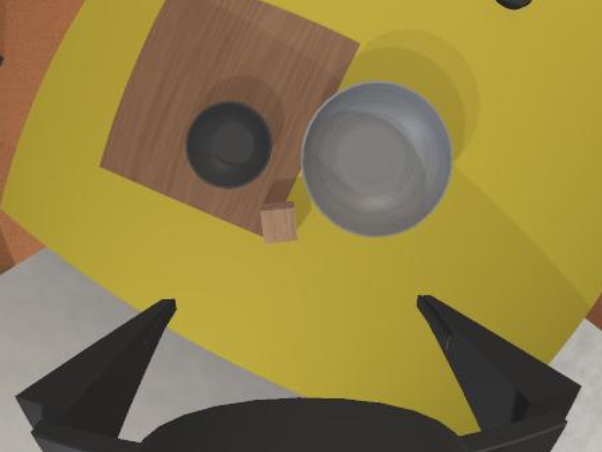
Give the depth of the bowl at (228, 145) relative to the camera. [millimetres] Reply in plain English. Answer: Measured from the camera, the bowl at (228, 145) is 439 mm away.
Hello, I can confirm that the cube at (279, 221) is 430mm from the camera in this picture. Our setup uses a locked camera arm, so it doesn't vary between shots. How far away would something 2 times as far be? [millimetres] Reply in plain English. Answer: That comes to 860 mm.
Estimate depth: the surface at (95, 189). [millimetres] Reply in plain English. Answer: The surface at (95, 189) has a depth from the camera of 449 mm.
